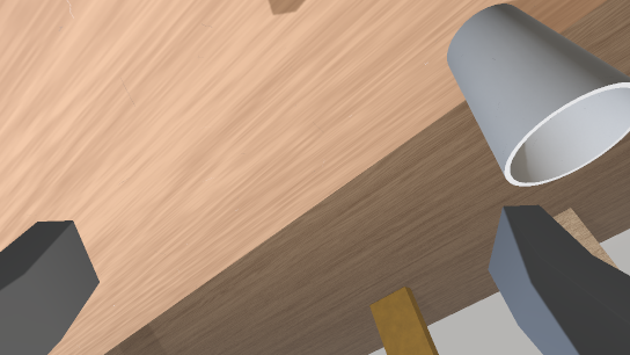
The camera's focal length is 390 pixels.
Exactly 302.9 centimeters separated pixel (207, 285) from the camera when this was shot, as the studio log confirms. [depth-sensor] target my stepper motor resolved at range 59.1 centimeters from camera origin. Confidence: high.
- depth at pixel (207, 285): 302.9 centimeters.
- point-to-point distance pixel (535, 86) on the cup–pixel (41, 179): 38.5 centimeters.
